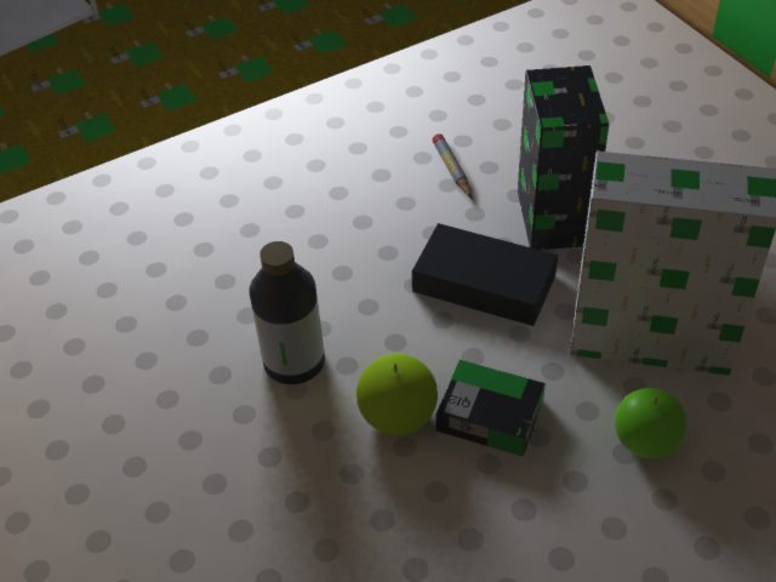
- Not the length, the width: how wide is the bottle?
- 6 cm
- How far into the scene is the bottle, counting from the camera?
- 99.5 cm
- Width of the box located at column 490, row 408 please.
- 8.6 cm
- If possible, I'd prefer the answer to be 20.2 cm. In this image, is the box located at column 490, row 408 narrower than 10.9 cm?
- Yes
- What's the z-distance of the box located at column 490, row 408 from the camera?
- 100.7 cm
